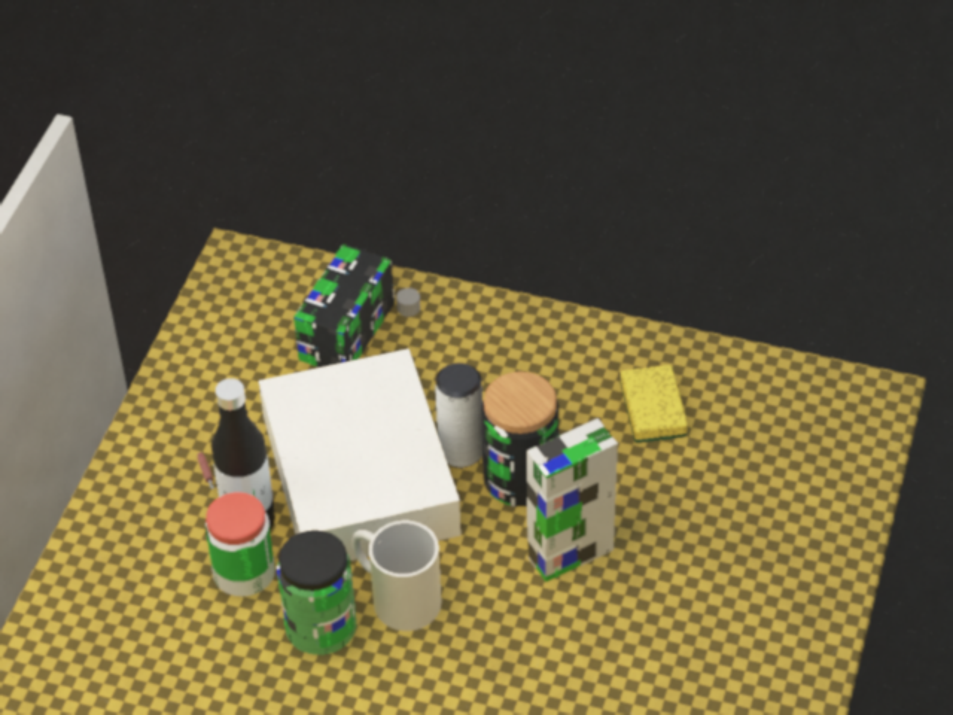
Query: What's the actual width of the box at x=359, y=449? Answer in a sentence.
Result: I'd say 19 centimetres.
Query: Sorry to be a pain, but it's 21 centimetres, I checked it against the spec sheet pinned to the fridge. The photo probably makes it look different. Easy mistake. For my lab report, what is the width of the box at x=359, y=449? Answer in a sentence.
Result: I'll go with the given 21 centimetres.
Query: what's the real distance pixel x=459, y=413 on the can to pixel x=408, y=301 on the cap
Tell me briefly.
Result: Straight line: 30 centimetres.
